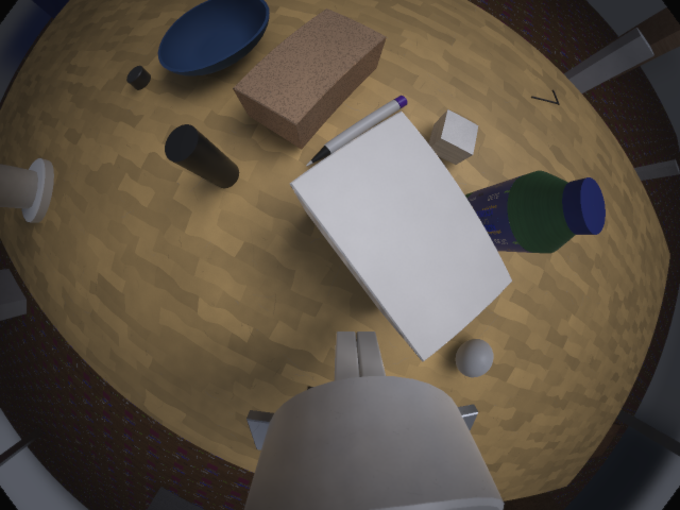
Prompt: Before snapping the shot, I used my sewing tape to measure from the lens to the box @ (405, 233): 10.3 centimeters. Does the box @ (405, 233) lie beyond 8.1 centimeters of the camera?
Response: yep

